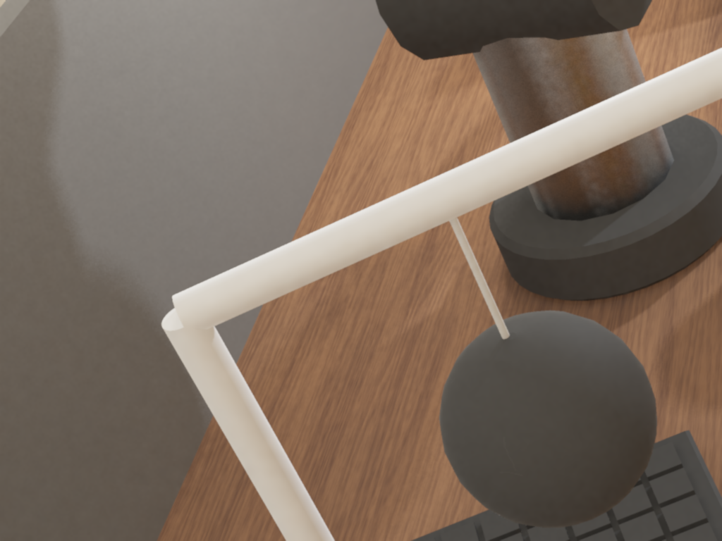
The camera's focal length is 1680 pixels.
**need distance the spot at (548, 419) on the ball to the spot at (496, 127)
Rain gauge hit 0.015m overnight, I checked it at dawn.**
about 0.682m

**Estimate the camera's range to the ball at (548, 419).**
about 0.413m

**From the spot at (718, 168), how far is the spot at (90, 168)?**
about 0.327m

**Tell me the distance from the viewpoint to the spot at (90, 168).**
about 0.873m

